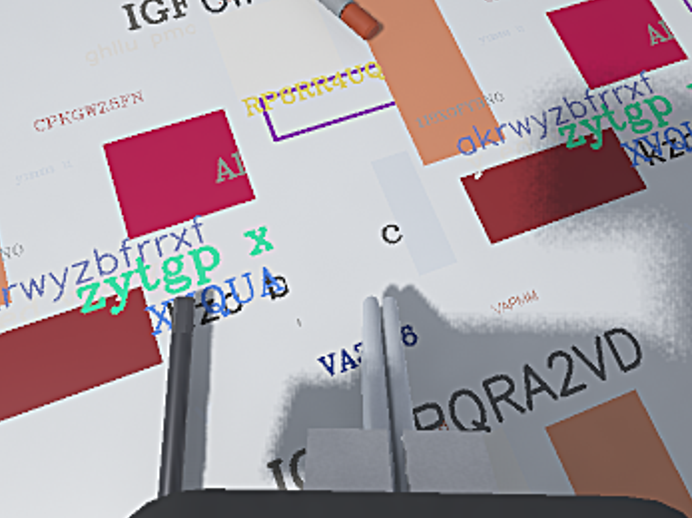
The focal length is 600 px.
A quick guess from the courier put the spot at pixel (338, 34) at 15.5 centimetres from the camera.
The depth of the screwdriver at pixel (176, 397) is 15 centimetres.
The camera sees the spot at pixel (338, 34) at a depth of 19.7 centimetres.
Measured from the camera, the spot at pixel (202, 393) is 16.1 centimetres away.
